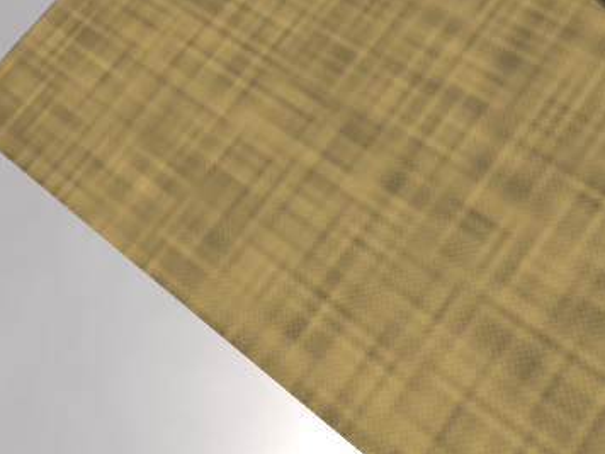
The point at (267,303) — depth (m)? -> 0.244
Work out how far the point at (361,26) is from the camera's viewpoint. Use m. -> 0.267
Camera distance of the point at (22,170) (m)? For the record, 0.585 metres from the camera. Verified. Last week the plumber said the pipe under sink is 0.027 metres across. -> 0.585
